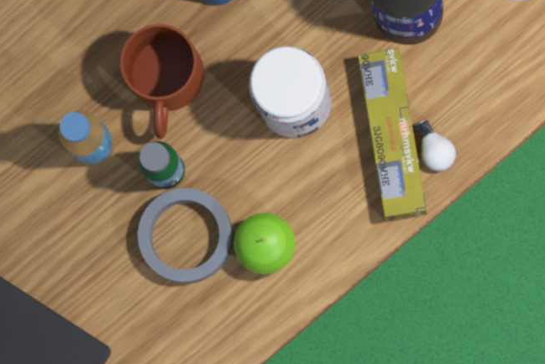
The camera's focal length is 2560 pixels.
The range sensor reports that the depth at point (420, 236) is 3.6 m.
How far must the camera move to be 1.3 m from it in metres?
2.3
